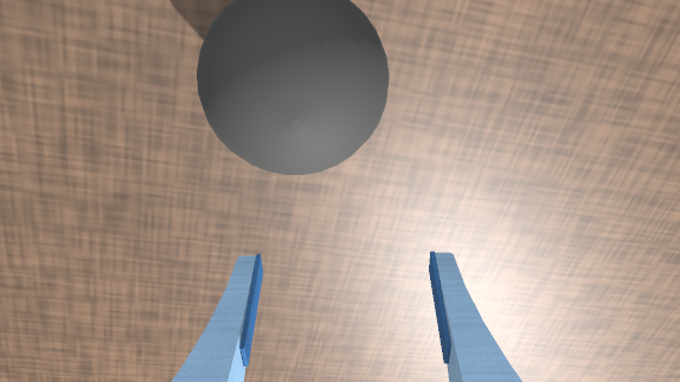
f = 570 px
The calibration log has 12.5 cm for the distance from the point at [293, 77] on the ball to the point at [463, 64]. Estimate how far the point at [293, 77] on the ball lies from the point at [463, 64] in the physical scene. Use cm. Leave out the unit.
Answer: 12.5
